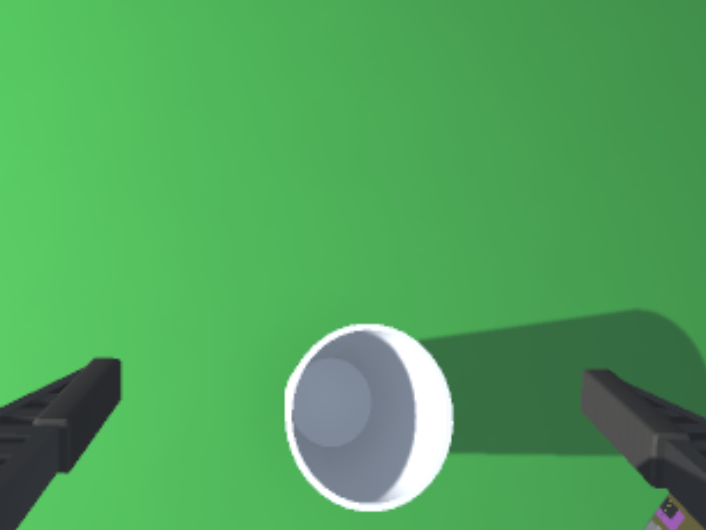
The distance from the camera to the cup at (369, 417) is 36.3 centimetres.
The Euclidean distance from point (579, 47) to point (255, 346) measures 34.6 centimetres.
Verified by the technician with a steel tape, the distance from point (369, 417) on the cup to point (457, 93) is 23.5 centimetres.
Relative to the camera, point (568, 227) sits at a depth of 42.4 centimetres.
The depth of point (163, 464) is 33.4 centimetres.
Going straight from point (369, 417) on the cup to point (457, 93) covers 23.5 centimetres.
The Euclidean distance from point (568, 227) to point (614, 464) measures 15.3 centimetres.
